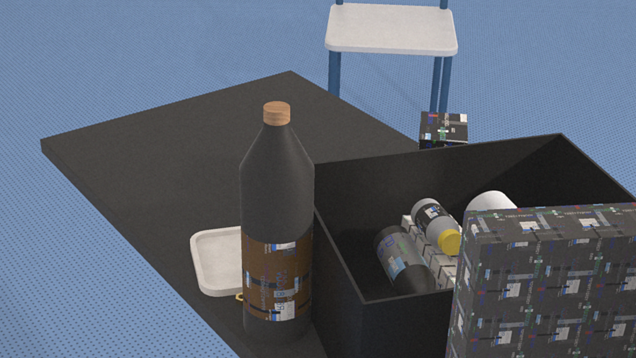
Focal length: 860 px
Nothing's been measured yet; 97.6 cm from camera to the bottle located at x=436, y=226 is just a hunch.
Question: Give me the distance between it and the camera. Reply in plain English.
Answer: It's 107 cm away.

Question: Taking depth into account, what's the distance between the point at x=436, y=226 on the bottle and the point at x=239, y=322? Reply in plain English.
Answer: Looks like 28.5 cm.

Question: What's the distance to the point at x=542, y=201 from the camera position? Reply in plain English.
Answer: Approximately 128.5 cm.

